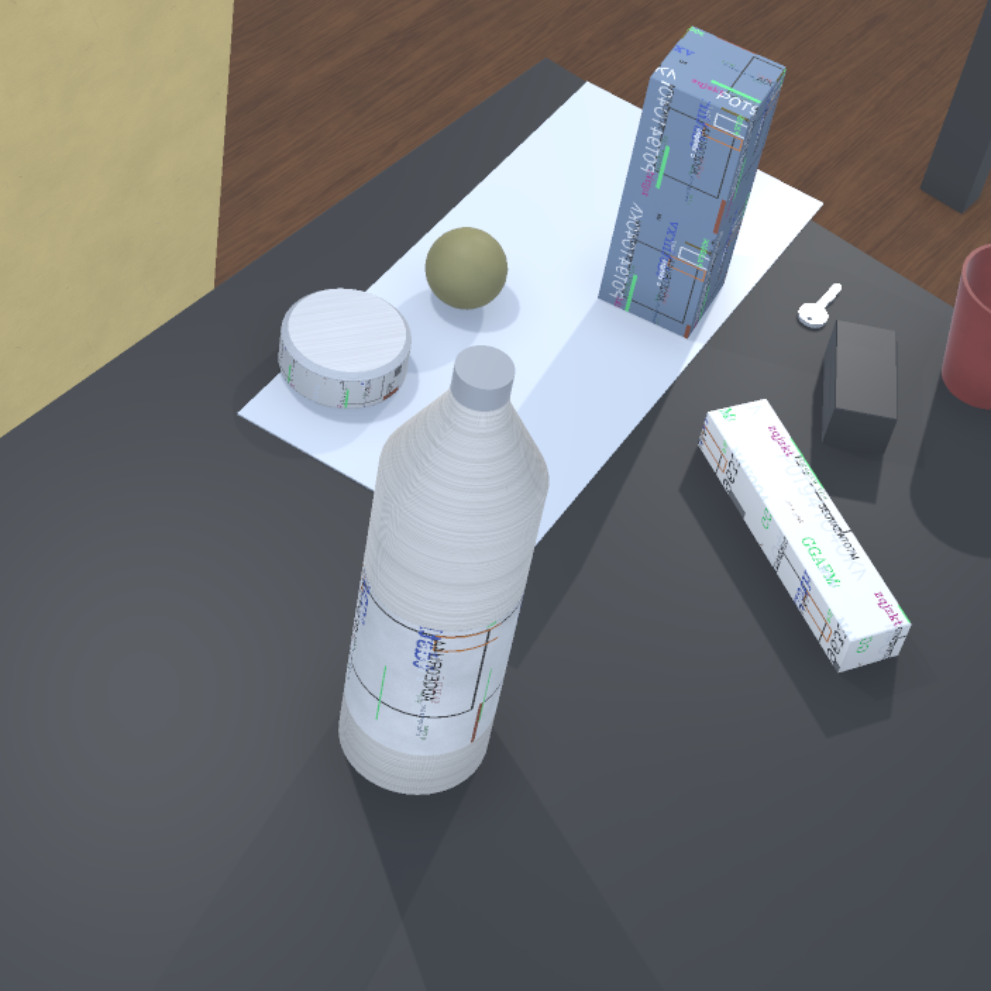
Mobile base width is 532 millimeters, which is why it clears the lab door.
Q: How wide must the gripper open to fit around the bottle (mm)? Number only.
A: 85
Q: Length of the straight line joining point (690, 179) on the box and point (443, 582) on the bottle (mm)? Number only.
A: 441
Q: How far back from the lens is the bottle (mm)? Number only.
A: 1173
